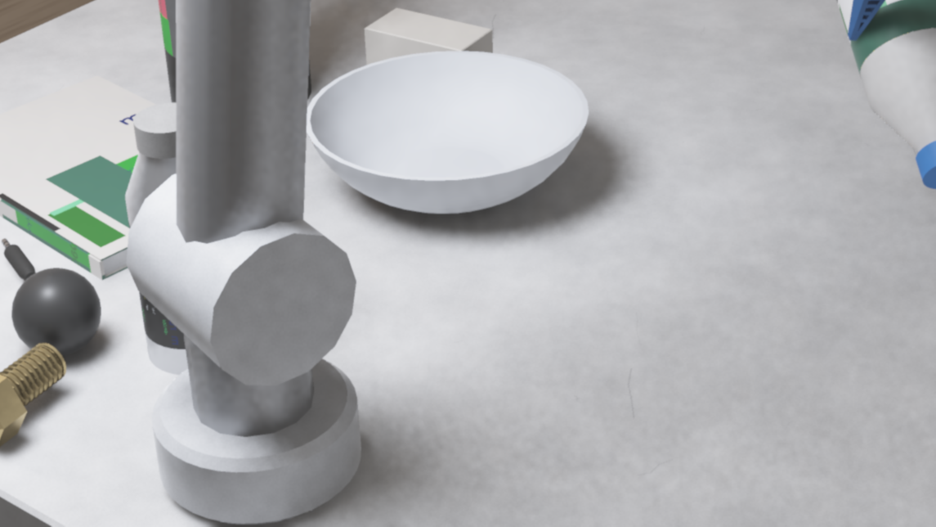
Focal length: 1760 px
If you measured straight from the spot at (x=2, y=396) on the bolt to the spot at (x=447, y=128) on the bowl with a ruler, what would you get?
34.2 centimetres.
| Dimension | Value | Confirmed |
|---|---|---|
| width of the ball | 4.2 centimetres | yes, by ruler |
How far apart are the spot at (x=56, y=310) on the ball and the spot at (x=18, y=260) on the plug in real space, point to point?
10 centimetres.
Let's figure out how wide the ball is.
4.2 centimetres.
